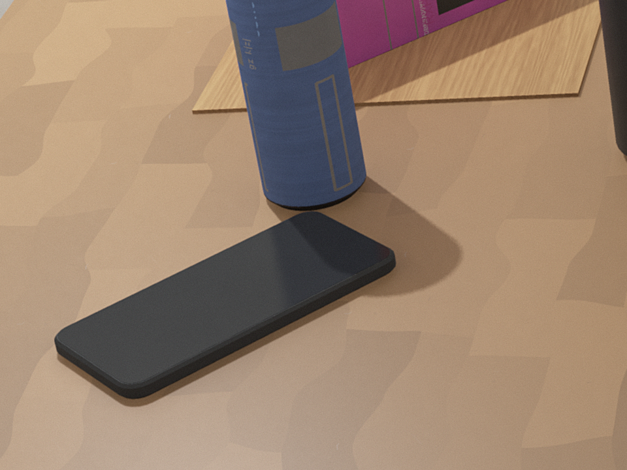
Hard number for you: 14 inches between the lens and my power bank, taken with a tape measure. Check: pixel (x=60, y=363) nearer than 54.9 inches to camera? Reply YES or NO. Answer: YES.
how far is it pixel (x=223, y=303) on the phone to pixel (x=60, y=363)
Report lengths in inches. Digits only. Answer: 3.2
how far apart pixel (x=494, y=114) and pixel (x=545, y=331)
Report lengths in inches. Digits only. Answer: 8.8
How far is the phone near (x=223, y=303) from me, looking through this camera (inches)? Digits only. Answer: 47.7
